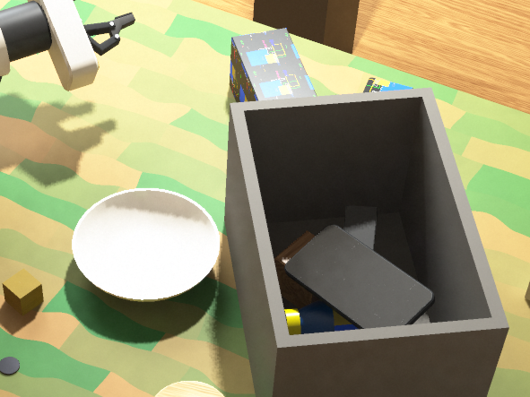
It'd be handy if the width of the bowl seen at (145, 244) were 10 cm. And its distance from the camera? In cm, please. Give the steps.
Actual size ~ 15.2 cm
Edges: (73, 245), (219, 245)
Size in pixels = 219 - 73 = 146 px
Focal length ~ 1370 px
Distance = focal length * actual size / size in pixels = 1370 * 15.2 / 146 = 142.6 cm
